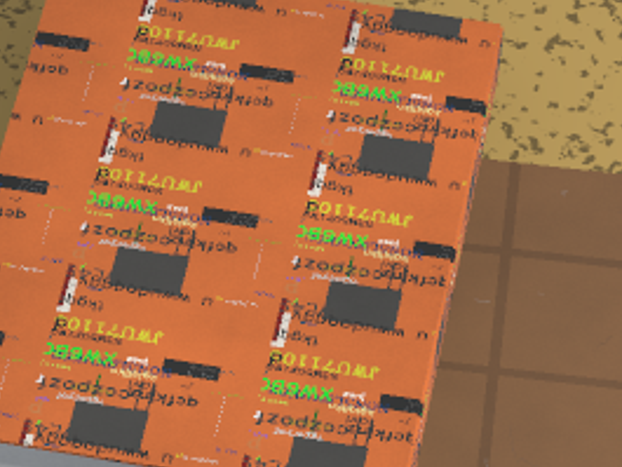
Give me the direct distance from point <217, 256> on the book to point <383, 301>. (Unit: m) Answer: 0.05
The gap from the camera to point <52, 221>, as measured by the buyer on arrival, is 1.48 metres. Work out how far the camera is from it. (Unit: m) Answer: 1.48
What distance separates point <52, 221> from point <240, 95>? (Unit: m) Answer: 0.07
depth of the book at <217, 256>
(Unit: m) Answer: 1.47
